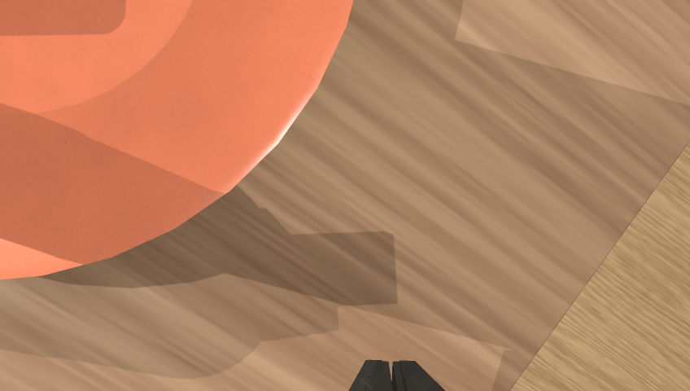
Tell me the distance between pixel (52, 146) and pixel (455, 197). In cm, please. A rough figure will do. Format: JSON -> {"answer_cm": 12}
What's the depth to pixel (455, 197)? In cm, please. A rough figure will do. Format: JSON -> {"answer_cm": 13}
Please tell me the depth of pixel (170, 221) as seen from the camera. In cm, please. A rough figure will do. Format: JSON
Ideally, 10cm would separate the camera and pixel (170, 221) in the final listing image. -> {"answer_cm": 11}
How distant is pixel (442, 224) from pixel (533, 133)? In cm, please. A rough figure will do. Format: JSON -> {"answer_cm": 4}
